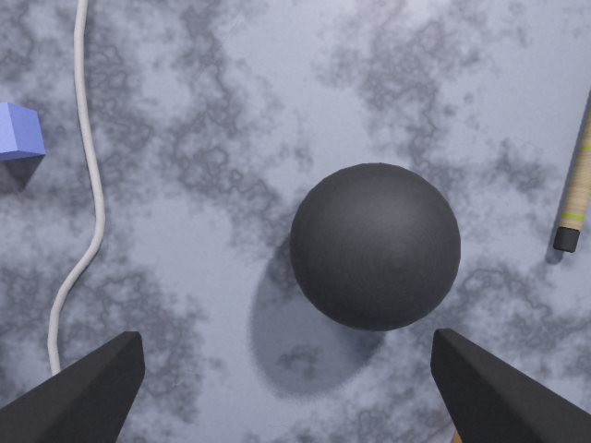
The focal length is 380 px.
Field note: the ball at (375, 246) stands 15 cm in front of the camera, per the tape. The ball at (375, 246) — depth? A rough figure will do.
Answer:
That's 15 cm.
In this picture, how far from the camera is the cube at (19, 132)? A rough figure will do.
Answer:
It's 20 cm away.
